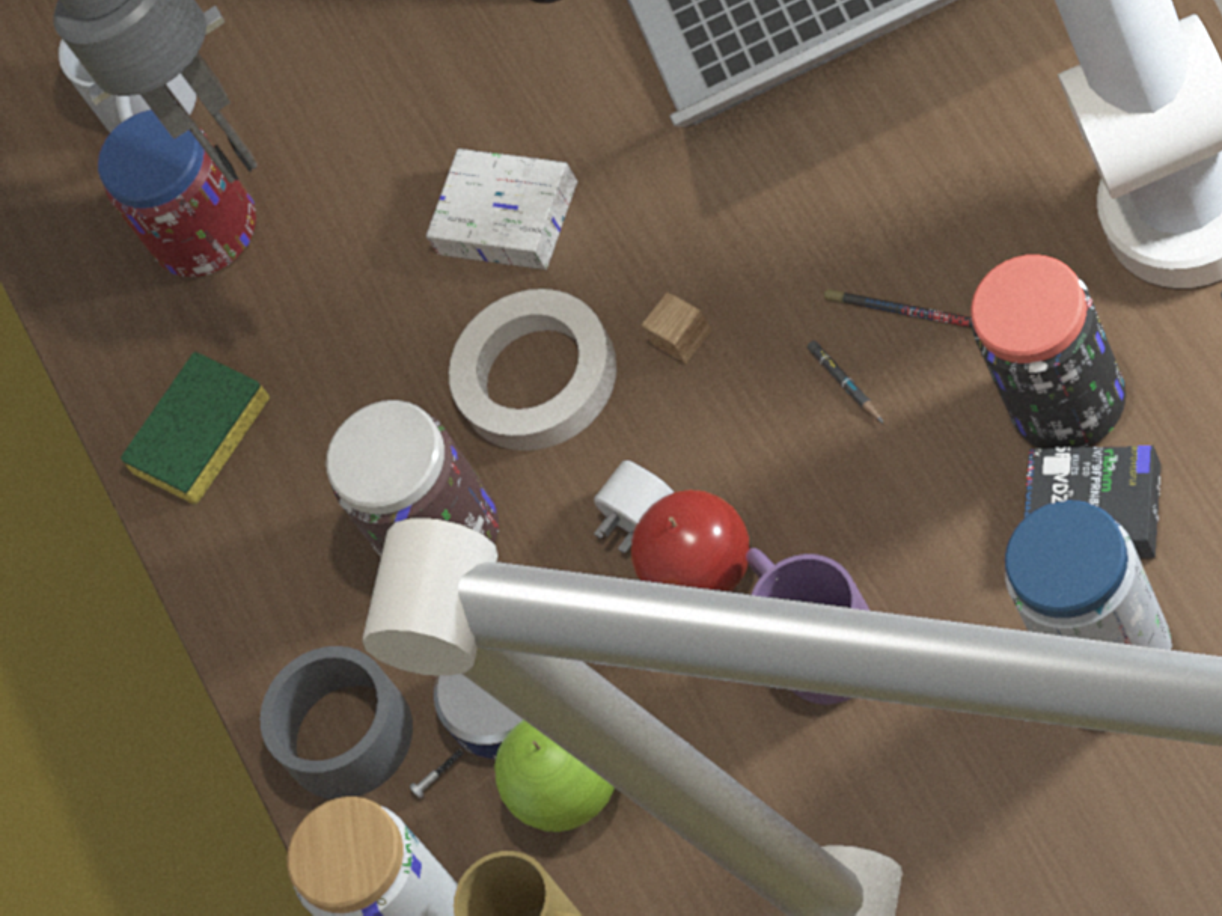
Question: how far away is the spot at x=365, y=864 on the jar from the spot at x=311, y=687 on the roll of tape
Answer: 0.8 feet.

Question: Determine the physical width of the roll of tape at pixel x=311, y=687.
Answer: 0.3 feet.

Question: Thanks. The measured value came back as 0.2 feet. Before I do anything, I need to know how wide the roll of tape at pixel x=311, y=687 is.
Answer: 0.2 feet.

